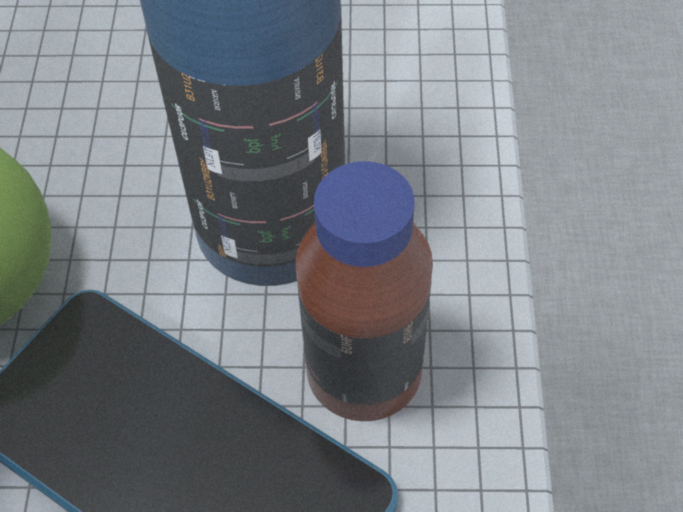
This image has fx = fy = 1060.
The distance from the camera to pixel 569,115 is 168.1 centimetres.
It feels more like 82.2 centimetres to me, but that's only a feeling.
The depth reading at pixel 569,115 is 168.1 centimetres.
